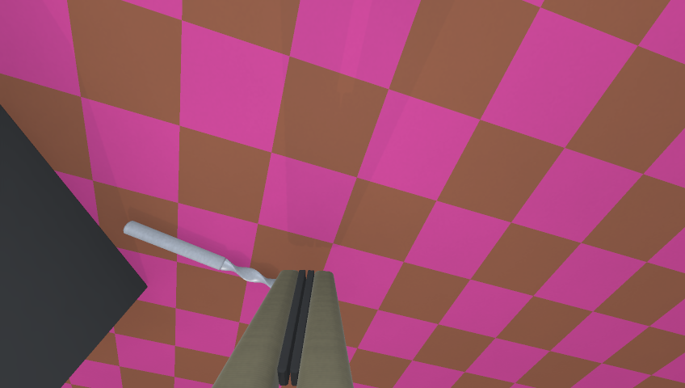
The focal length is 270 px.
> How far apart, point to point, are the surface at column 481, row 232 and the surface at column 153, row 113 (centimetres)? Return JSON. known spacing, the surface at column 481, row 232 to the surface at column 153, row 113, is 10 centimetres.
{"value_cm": 10}
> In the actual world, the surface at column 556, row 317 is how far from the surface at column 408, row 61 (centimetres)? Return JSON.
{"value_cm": 10.8}
